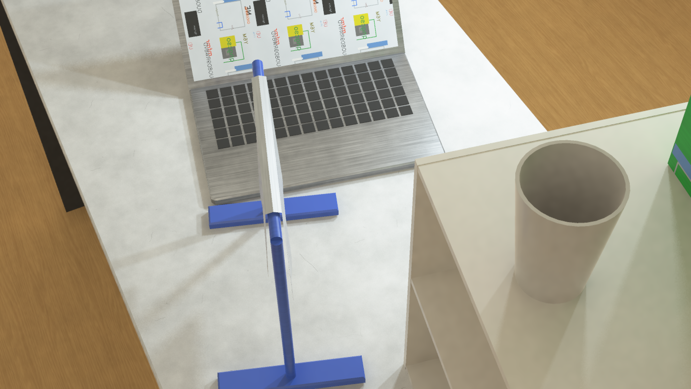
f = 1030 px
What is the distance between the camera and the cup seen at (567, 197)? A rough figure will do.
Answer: 78 centimetres.
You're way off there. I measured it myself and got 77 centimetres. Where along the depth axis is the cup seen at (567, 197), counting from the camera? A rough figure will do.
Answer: That's 77 centimetres.
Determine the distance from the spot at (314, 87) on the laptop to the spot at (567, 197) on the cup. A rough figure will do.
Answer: I get 67 centimetres.
